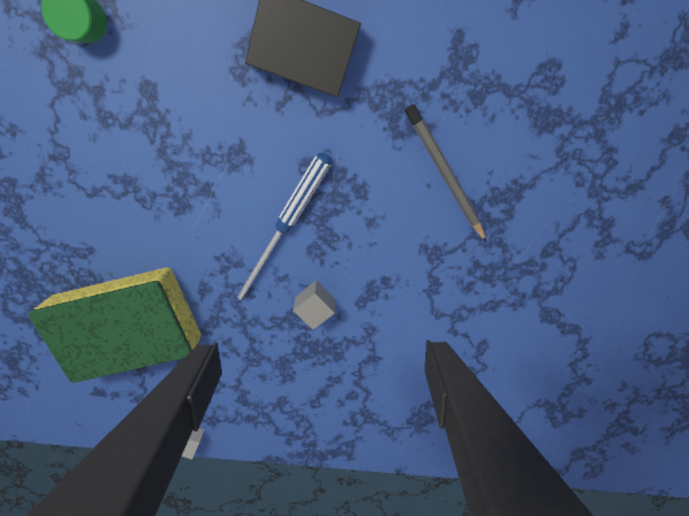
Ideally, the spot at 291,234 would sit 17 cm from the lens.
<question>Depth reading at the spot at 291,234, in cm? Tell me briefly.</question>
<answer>I'd estimate 34.3 cm.</answer>
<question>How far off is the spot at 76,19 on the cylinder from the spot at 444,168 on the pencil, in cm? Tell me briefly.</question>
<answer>That's roughly 25.9 cm.</answer>
